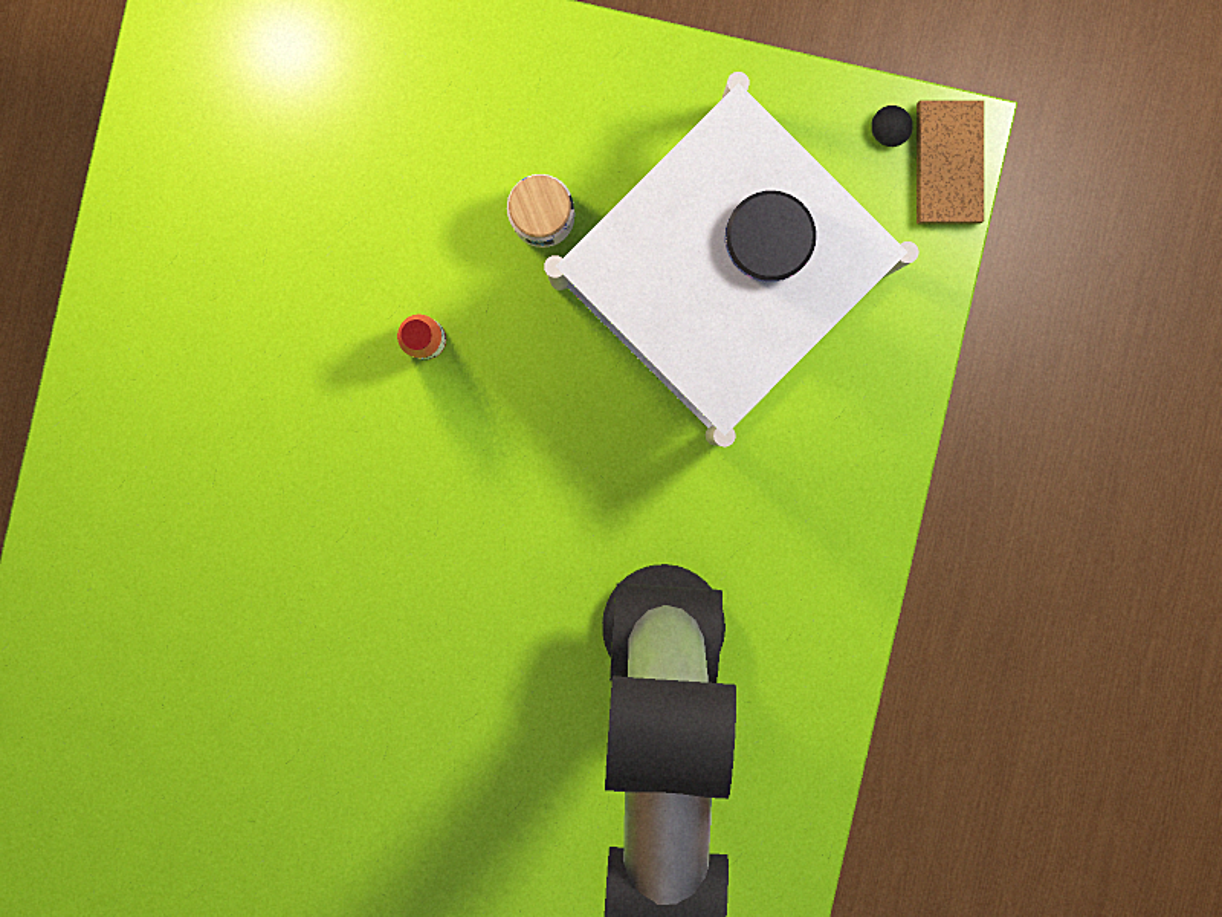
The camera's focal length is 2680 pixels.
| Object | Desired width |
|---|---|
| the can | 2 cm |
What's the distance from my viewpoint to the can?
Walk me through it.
Real size ≈ 8.3 cm
Opposite edges: (726, 236), (814, 236)
Size in the image = 814 - 726 = 88 px
Distance from the camera = focal length × real size / size in the image = 2680 × 8.3 / 88 = 252.8 cm
